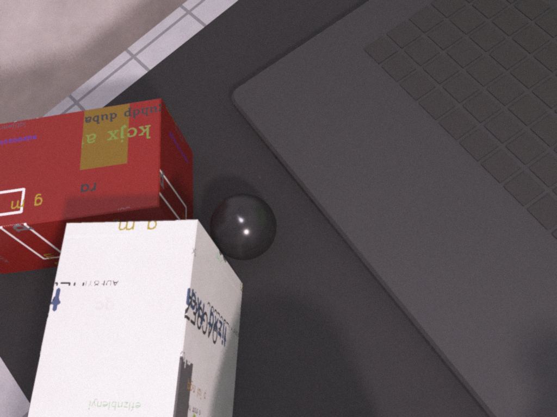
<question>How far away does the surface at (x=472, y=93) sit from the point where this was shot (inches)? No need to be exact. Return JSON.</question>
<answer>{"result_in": 16}</answer>
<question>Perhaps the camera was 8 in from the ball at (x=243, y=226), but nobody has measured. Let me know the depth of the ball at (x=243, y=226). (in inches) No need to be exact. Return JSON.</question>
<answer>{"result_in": 15}</answer>
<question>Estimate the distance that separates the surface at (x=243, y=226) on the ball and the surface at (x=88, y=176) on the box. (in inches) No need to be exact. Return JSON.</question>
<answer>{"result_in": 4}</answer>
